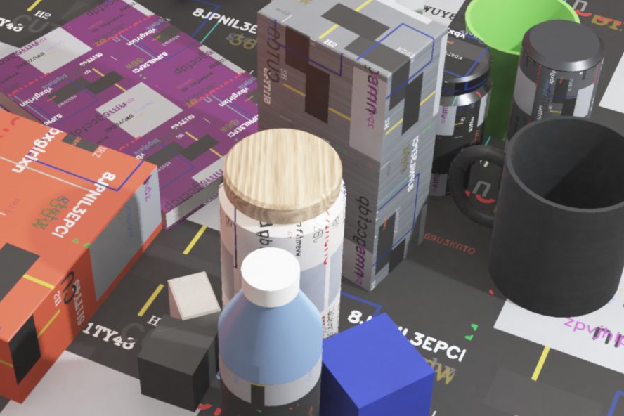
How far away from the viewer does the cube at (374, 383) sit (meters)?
0.748 metres
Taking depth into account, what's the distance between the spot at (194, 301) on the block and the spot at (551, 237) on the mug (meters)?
0.223 metres
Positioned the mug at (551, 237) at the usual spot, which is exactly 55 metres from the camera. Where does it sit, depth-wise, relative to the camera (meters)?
That 55 metres doesn't fit this picture. I'd estimate 0.808 metres.
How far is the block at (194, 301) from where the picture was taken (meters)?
0.81 metres
